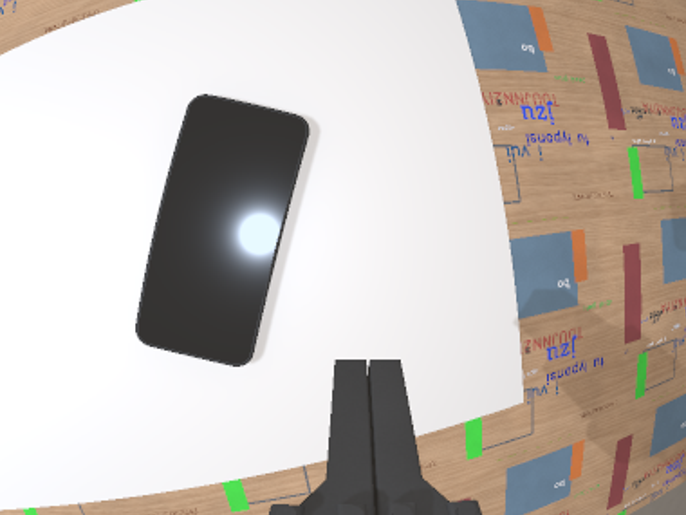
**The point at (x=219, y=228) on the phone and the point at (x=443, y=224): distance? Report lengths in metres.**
about 0.131 meters

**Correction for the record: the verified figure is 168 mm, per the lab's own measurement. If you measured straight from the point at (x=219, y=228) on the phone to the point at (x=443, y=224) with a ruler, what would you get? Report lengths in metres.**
0.168 meters

